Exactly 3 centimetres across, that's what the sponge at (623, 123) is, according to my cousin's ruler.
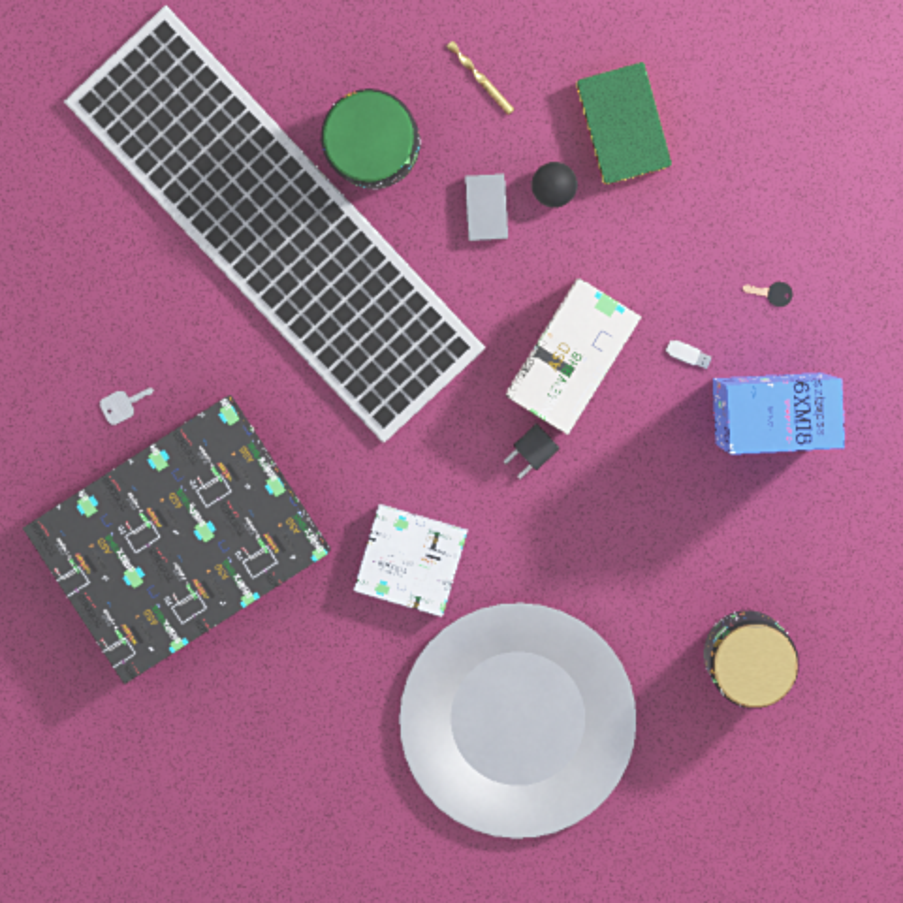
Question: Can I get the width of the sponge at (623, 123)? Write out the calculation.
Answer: Physical size ≈ 3.0 cm (given)
Answer: 3.0 cm
